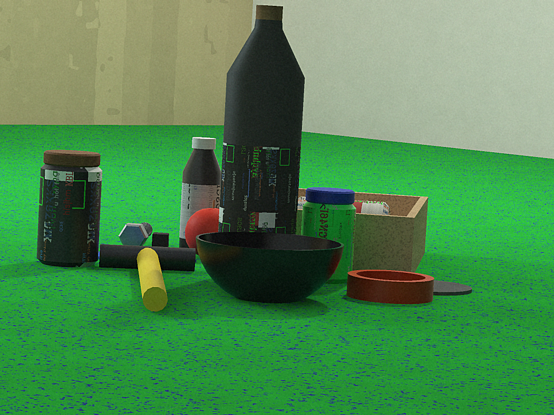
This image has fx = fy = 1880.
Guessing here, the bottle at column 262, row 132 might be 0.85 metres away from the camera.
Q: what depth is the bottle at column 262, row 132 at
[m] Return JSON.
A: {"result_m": 2.08}
